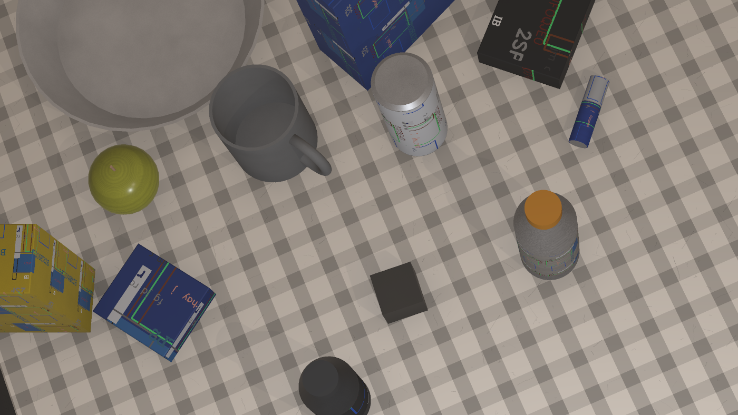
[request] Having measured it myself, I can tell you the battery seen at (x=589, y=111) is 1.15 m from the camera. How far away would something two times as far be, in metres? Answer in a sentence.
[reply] It works out to 2.3 m.
